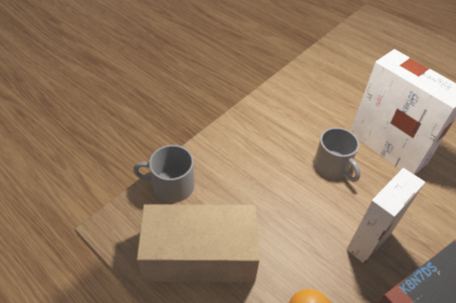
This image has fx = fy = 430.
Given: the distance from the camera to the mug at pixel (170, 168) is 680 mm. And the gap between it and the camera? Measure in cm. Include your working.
Distance from the camera ≈ 68.0 cm, as given
Answer: 68.0 cm
